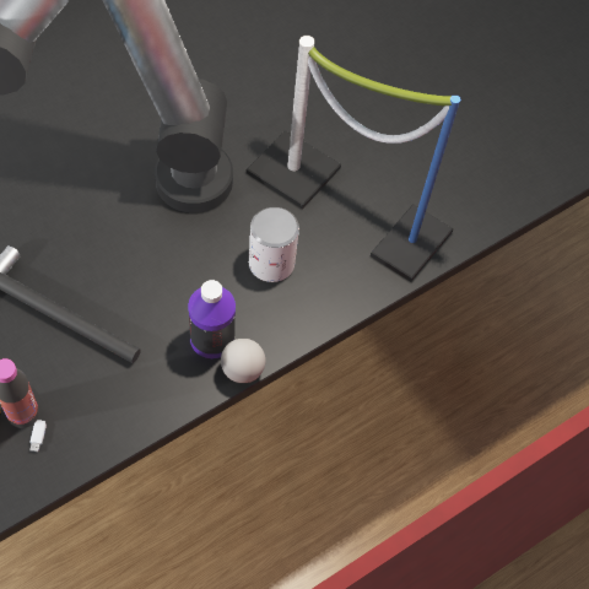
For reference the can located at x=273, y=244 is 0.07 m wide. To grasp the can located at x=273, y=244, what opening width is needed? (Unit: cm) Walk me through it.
Physical size = 7.0 cm (as stated)
There's nothing to calculate: the width is 7.0 cm.
